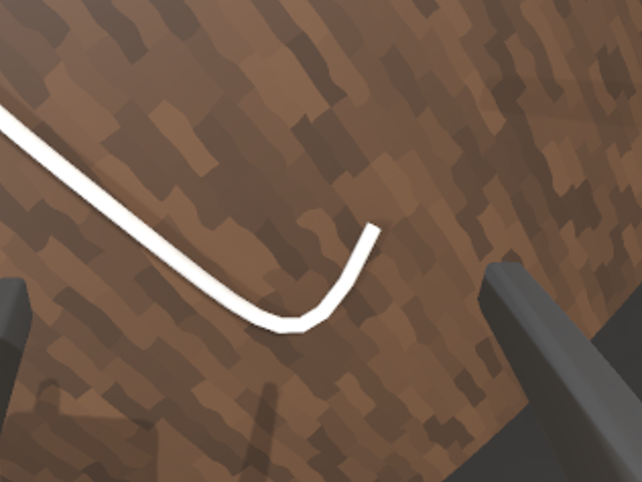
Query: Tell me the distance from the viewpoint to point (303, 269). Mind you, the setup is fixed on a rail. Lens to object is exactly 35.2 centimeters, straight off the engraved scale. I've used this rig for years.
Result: 35.2 centimeters
